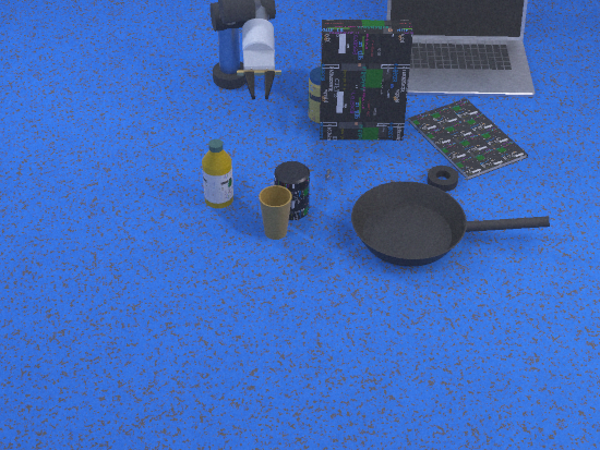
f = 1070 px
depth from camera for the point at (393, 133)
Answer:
246 centimeters
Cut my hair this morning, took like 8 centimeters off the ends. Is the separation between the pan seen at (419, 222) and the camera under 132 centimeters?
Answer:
No
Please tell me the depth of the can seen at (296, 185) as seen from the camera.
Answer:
220 centimeters
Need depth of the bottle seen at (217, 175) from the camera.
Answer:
224 centimeters
